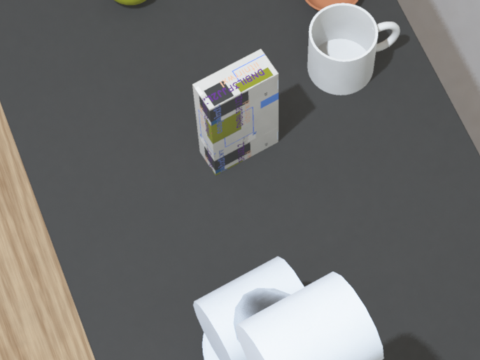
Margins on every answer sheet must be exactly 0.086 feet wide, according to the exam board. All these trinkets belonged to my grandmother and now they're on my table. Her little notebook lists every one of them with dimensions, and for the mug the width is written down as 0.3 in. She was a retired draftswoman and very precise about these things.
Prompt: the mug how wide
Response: 0.3 in can't be right. It looks like about 0.3 feet.

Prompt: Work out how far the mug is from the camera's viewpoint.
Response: 5.7 feet

